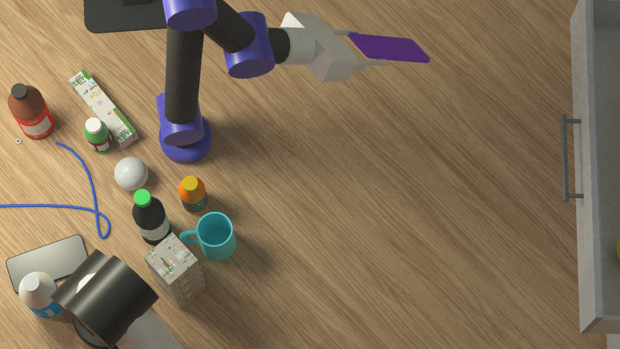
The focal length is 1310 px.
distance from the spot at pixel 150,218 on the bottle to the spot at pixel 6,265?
0.34 metres.

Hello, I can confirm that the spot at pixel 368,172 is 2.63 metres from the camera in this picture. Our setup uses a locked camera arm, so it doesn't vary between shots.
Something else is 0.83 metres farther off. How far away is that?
3.46 metres.

